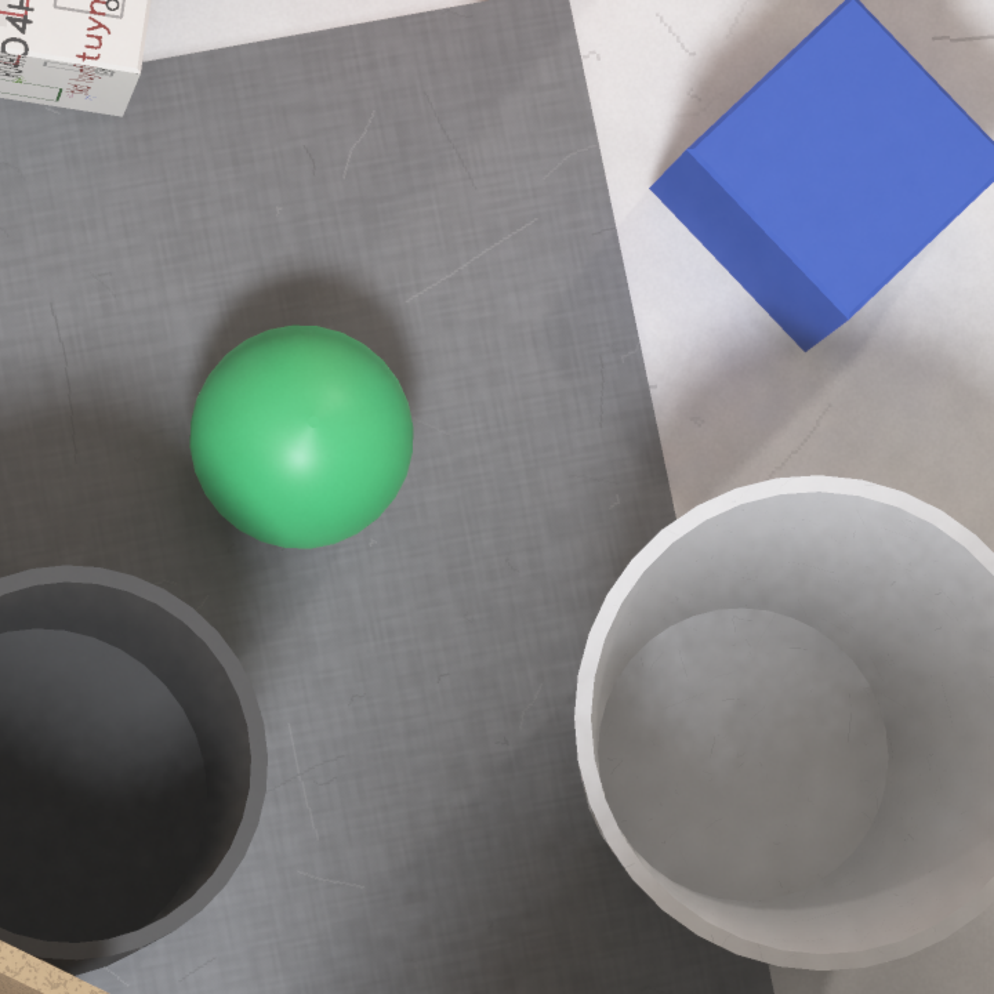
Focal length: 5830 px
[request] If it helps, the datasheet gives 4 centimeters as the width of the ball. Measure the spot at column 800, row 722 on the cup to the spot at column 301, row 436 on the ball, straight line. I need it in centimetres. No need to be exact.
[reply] 11 centimeters
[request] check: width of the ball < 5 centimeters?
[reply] yes
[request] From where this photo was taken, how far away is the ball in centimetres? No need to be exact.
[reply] 105 centimeters
